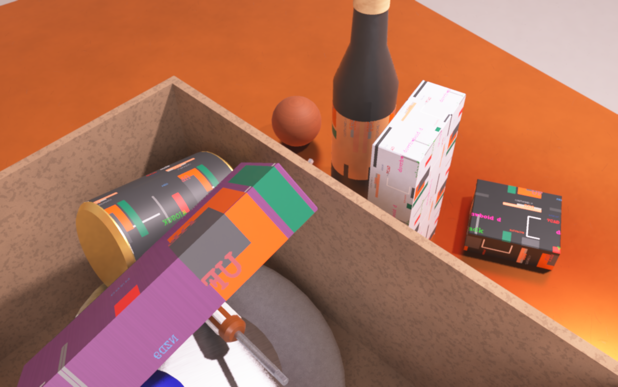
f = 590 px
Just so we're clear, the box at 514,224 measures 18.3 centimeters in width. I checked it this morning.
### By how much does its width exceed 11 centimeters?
7.3 centimeters.

